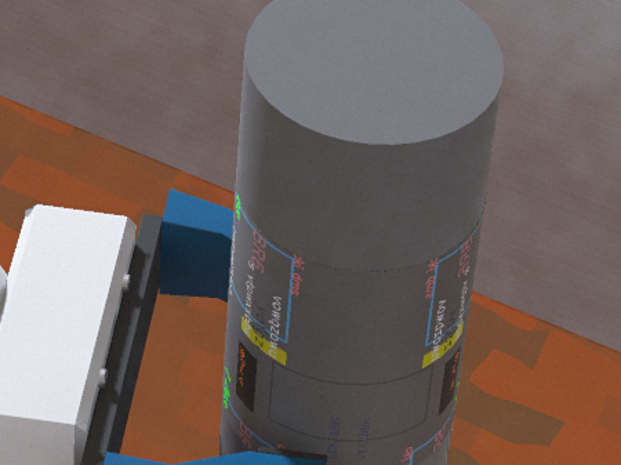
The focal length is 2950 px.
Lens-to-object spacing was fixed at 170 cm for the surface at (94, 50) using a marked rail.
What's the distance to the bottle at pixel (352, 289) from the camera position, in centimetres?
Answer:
84.9 cm
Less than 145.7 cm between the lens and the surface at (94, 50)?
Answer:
no
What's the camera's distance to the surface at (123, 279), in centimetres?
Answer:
93.9 cm
